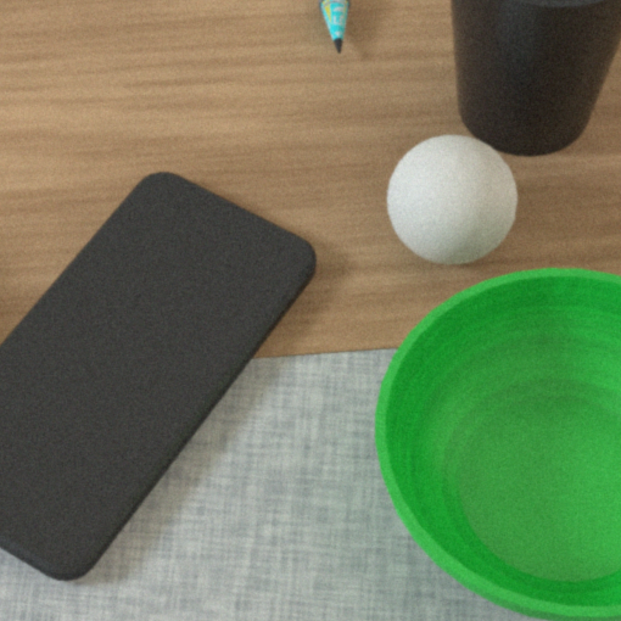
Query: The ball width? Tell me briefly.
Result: 40 millimeters or so.
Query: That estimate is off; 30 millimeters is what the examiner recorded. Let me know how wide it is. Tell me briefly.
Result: 30 millimeters
